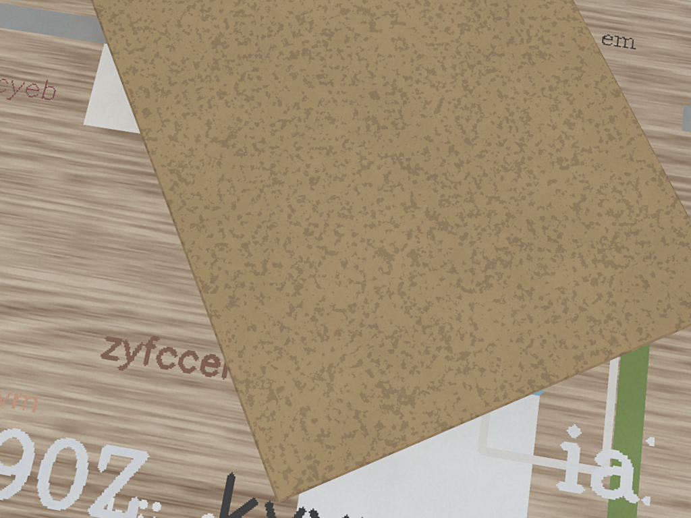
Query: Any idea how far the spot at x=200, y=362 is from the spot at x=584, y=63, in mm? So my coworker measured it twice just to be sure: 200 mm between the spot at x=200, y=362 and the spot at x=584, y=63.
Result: 200 mm
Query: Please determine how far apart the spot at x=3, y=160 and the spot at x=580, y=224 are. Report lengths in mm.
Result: 250 mm
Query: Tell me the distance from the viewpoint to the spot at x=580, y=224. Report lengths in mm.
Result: 248 mm
